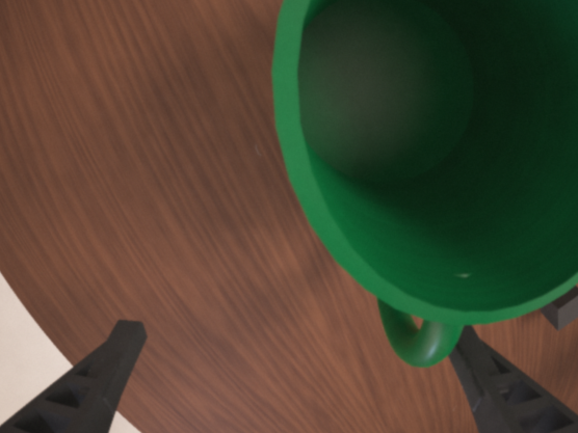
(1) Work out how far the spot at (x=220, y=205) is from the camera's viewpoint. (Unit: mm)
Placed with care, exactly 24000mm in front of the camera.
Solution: I think there's been a mix-up: it looks like 135mm, not 24000mm.
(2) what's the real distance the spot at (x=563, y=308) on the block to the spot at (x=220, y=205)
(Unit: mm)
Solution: 183mm.
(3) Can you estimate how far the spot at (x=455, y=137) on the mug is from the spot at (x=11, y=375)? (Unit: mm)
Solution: 1818mm.
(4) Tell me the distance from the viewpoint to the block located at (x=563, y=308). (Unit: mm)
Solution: 139mm.
